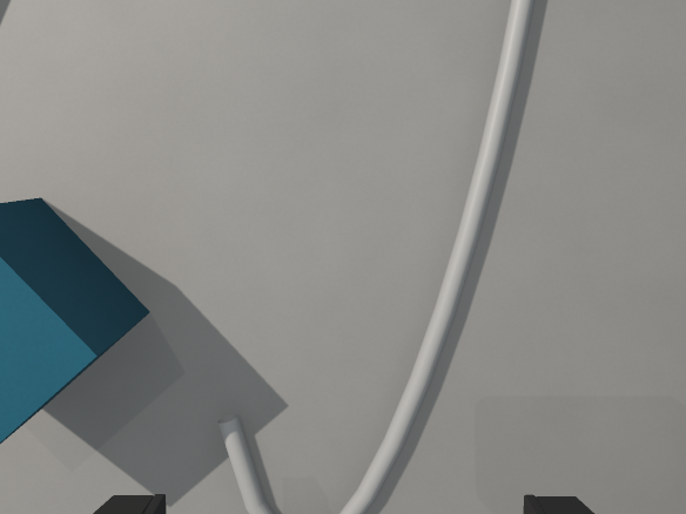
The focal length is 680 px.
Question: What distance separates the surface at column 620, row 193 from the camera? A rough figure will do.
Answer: Around 21 cm

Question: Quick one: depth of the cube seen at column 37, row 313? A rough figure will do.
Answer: Around 16 cm

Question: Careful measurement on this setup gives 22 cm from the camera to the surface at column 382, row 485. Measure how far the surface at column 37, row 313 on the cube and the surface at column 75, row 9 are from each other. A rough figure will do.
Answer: Around 9 cm

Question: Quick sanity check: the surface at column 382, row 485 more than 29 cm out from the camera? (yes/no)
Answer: No

